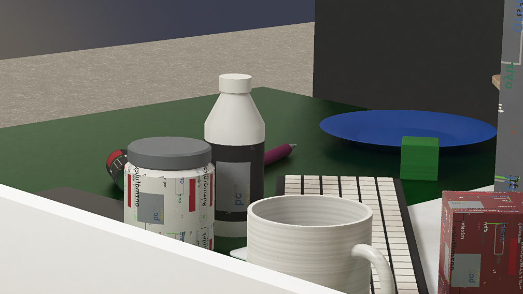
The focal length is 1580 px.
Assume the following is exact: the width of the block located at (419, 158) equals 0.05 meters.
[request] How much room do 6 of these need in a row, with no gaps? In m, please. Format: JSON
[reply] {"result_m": 0.3}
